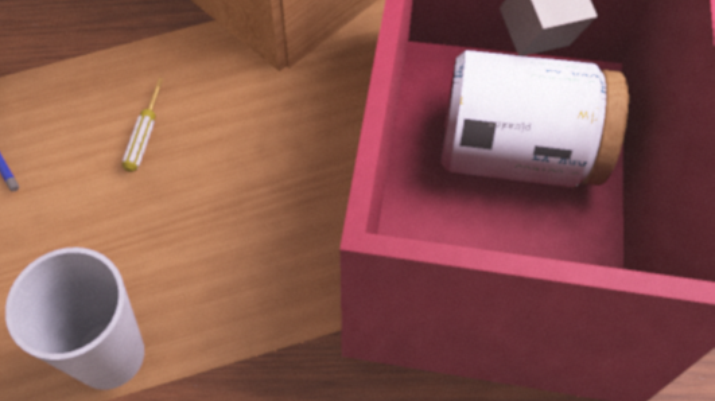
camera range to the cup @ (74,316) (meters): 0.538
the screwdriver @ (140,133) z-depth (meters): 0.63
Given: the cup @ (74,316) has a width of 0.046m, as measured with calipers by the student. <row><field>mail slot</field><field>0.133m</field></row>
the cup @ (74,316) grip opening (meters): 0.046
